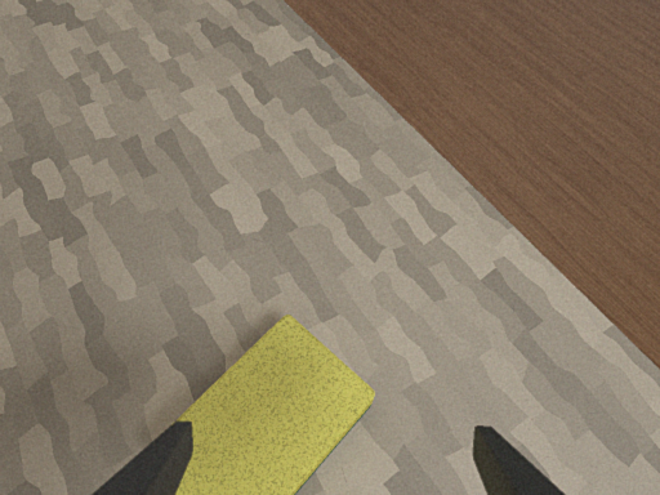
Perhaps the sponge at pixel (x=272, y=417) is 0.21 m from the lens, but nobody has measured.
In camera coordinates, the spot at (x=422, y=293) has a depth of 0.31 m.
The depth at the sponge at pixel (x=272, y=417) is 0.25 m.
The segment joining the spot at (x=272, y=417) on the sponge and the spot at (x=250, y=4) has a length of 0.4 m.
